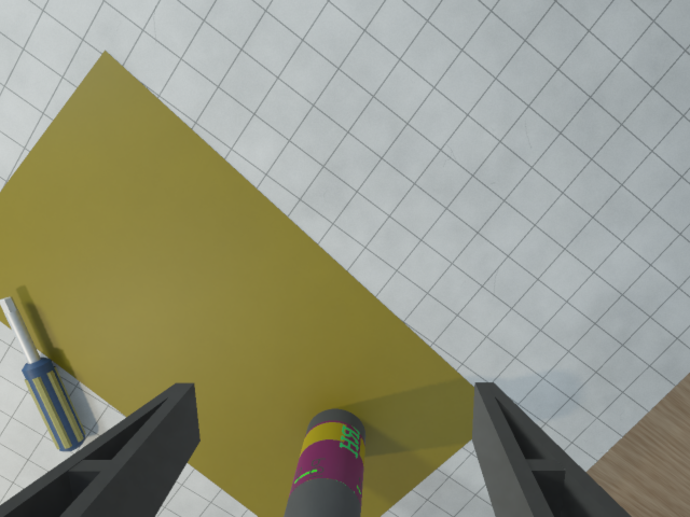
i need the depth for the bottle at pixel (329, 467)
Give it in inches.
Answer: 11.2 inches.
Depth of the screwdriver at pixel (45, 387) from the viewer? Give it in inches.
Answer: 13.5 inches.
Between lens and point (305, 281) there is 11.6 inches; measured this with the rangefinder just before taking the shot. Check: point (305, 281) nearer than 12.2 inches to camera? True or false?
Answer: True.
